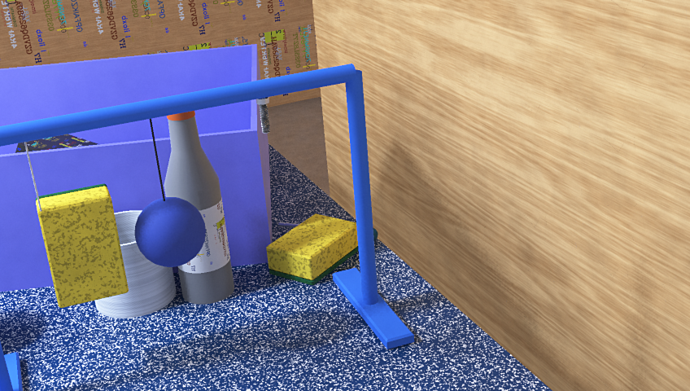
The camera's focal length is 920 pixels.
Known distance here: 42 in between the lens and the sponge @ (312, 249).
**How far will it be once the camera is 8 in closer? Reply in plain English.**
That comes to 34 in.

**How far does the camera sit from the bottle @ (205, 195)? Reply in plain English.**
The camera is 39 in from the bottle @ (205, 195).

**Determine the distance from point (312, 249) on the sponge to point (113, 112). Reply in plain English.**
It comes to 13 in.

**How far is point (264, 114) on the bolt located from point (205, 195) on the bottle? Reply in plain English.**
6 in

